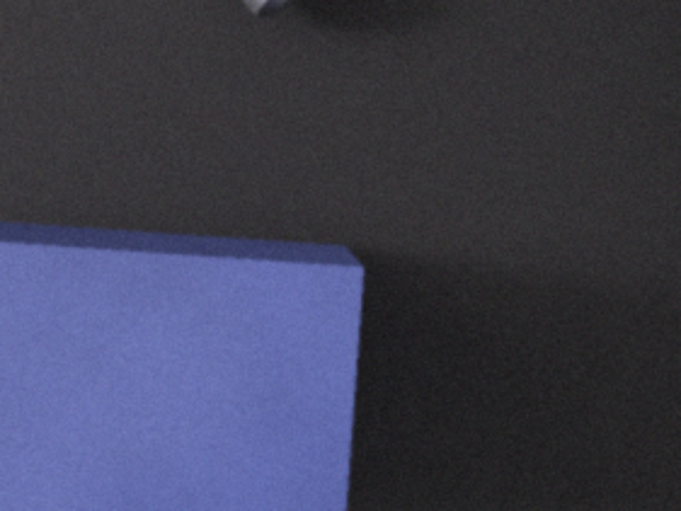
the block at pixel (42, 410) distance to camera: 0.135 m
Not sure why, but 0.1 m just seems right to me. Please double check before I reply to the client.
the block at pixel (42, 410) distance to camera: 0.135 m
